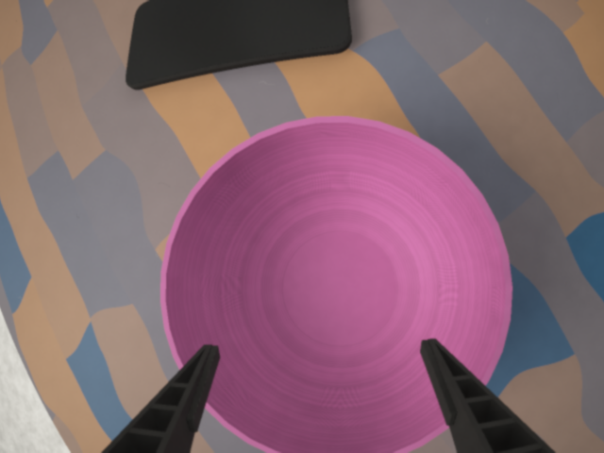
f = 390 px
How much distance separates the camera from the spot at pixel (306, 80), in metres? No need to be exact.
0.23 m

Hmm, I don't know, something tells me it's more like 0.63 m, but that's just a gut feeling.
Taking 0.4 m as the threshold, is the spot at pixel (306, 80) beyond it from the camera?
nope

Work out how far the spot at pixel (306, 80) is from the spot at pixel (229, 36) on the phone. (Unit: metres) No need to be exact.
0.06 m

